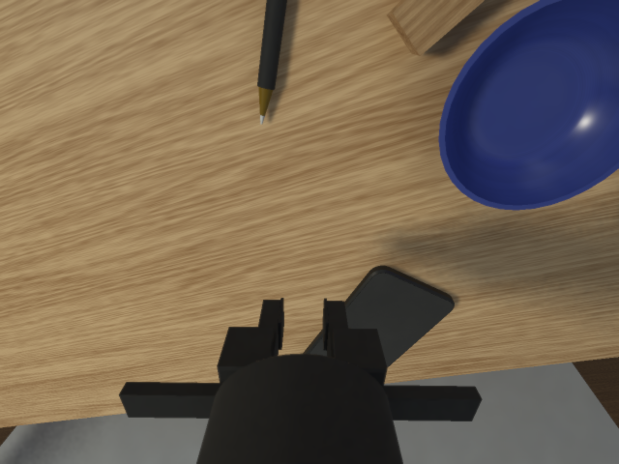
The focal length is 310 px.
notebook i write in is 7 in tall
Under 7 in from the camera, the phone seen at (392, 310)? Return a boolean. False
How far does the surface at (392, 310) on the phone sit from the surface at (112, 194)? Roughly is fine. 9 in.
